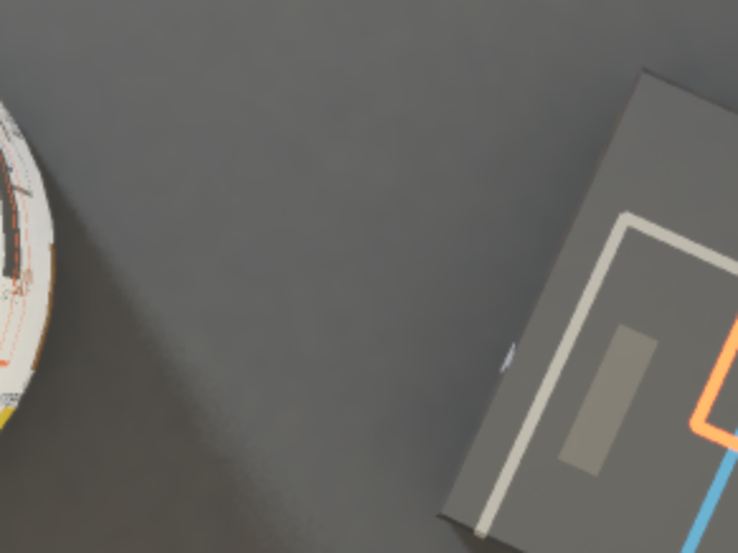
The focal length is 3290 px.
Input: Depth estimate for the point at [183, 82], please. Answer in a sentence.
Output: It's about 53.5 centimeters away.
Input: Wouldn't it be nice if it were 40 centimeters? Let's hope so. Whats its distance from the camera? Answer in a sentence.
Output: I'd say 53.5 centimeters.
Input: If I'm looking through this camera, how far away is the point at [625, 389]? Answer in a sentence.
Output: That's 49.9 centimeters.
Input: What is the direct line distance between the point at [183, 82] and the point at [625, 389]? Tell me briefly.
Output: Around 9.1 centimeters.
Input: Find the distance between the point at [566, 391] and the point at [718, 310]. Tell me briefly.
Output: Roughly 2.6 centimeters in a straight line.
